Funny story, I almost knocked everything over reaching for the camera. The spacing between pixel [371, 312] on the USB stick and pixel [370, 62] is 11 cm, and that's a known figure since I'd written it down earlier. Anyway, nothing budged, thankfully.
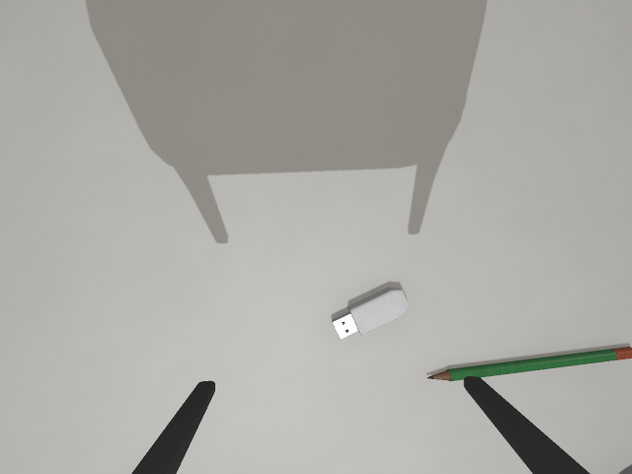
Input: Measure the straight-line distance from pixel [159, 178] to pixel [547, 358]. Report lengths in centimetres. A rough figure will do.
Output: ~20 cm
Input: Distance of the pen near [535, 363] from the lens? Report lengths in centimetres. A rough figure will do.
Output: ~19 cm
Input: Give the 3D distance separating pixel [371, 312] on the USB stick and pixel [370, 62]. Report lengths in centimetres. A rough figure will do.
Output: 11 cm
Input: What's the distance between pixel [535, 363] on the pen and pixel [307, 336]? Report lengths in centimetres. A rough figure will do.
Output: ~11 cm
